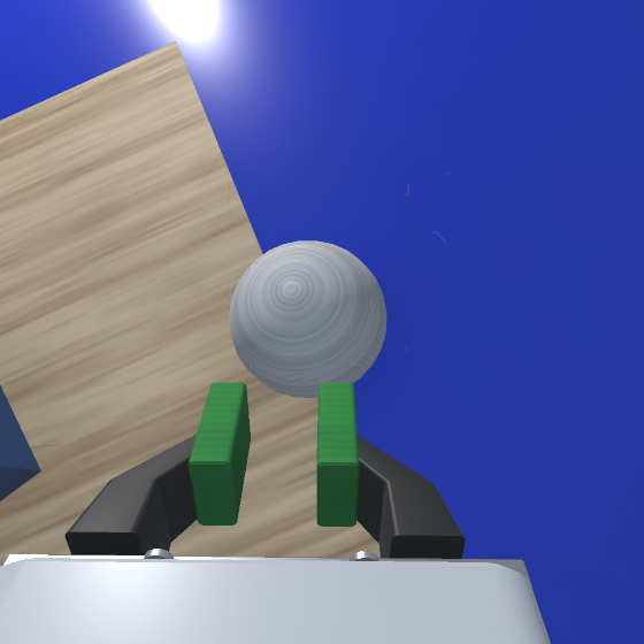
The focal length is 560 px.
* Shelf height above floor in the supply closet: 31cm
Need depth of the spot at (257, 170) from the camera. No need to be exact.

approximately 31cm

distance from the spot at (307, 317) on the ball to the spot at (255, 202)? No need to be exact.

approximately 12cm

